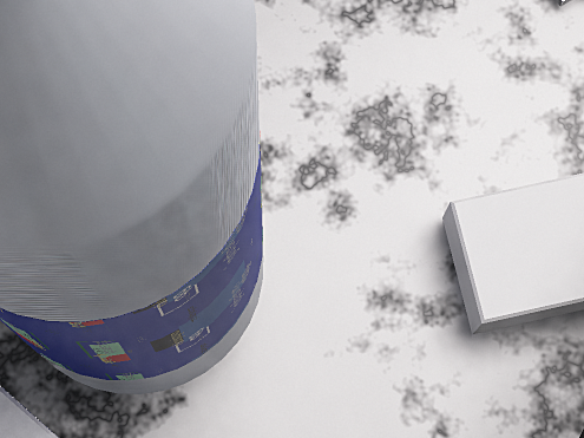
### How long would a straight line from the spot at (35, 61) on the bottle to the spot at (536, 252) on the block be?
27.7 cm or so.

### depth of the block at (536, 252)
The depth is 47.3 cm.

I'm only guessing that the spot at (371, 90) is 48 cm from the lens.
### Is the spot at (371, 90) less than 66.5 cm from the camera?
yes

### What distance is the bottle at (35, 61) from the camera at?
I'd say 22.7 cm.

